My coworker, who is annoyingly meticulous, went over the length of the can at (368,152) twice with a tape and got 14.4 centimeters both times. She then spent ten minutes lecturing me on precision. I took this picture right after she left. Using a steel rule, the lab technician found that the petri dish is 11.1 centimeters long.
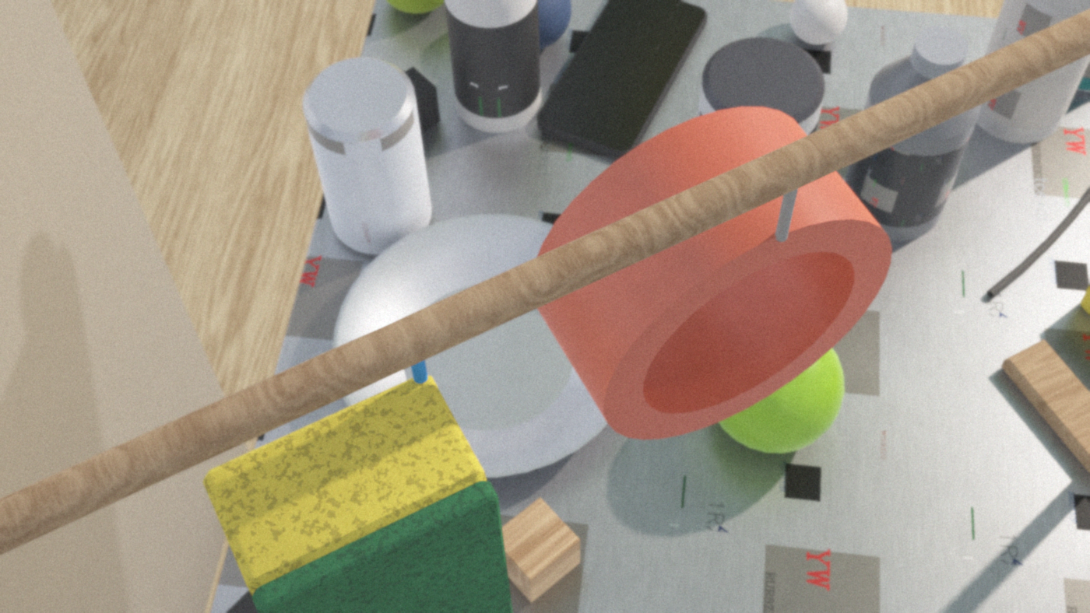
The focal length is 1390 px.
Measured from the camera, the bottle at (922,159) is 97 centimeters away.
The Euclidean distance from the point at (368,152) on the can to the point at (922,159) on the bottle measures 38.6 centimeters.
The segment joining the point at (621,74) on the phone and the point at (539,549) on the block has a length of 43.5 centimeters.
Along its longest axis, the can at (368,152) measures 14.4 centimeters.
